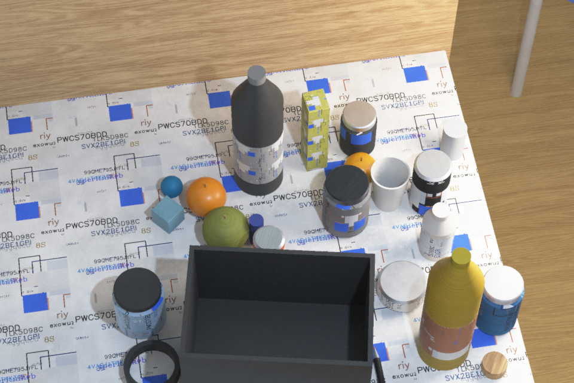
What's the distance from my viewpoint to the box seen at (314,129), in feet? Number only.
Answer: 8.8
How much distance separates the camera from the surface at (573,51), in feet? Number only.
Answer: 13
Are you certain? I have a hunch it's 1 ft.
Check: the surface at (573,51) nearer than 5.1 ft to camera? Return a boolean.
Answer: false
